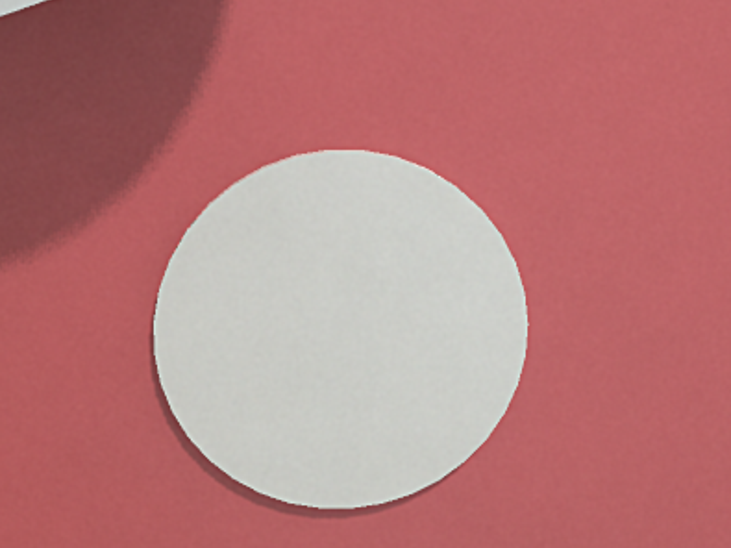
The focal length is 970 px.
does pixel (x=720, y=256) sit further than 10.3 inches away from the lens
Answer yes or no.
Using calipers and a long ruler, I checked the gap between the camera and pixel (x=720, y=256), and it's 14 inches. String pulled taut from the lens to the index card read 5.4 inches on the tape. Yes
